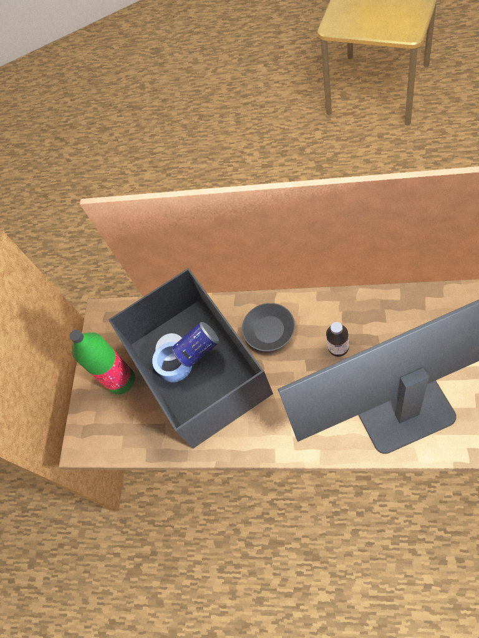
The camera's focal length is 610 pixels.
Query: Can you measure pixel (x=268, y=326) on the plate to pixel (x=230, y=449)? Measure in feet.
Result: I'd say 1.2 ft.
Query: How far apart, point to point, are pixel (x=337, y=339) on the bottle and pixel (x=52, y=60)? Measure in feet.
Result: The distance is about 9.2 ft.
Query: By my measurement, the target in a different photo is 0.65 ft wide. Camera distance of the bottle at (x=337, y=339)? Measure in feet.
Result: Around 5.2 ft.
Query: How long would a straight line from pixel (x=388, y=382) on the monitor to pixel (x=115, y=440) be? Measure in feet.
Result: approx 2.6 ft
